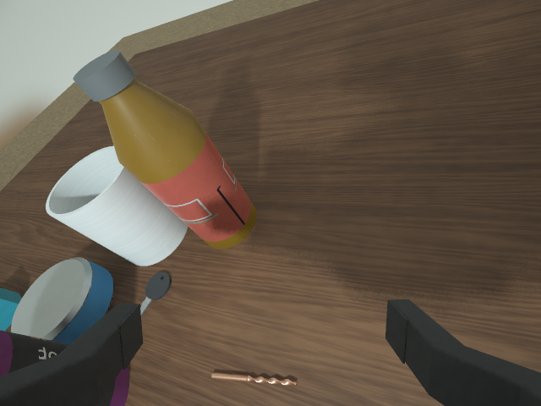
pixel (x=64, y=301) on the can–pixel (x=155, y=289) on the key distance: 77 mm
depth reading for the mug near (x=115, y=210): 220 mm
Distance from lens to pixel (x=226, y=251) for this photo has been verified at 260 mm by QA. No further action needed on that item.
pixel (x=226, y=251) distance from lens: 260 mm
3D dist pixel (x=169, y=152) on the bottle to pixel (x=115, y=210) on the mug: 91 mm
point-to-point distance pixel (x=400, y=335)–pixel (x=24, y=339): 217 mm
